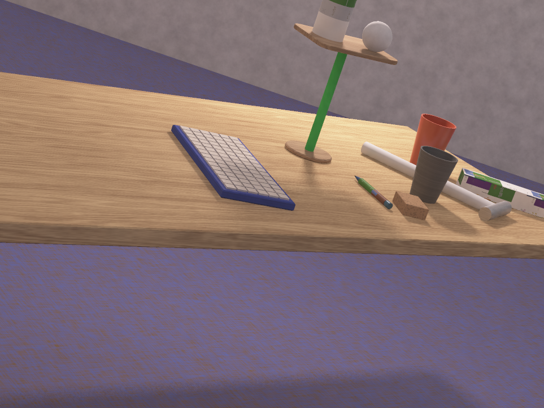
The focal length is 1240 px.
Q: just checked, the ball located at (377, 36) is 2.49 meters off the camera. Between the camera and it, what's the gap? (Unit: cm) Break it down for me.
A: Distance from the camera ≈ 249.0 cm (as stated)
There's nothing to calculate: the depth is 249.0 cm.
